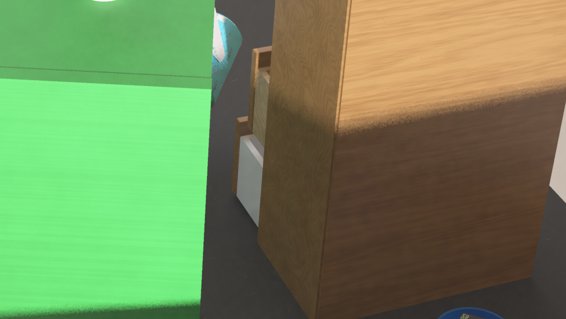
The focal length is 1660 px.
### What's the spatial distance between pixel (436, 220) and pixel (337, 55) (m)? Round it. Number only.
0.3

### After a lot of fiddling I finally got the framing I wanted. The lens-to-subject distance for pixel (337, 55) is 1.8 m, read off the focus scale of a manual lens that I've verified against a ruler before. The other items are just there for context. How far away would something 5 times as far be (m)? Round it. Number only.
9

